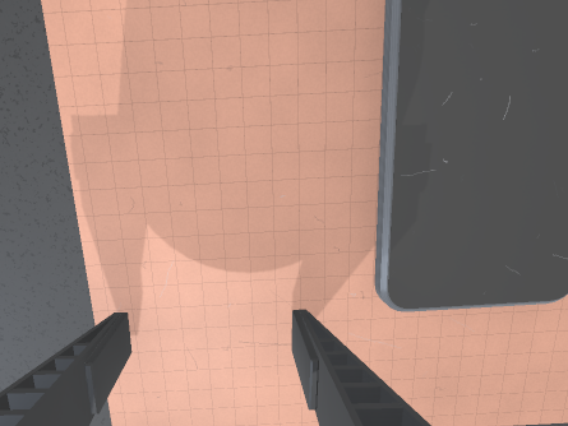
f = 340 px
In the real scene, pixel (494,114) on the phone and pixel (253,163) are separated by 7.5 cm, point to point.
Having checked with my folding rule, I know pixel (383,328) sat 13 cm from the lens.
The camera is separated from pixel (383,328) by 13 cm.
